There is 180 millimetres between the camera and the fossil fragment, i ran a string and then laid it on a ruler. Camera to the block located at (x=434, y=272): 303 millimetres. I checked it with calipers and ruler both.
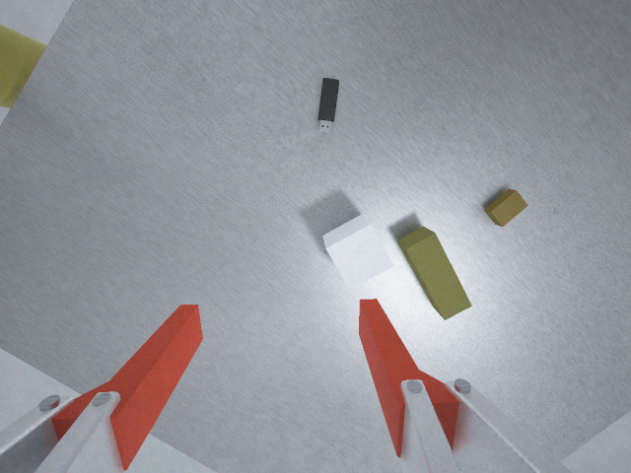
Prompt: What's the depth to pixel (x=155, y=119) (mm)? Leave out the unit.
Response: 284

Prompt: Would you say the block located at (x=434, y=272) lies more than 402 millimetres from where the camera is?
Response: Nope.

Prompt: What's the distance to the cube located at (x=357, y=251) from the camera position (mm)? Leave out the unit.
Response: 274

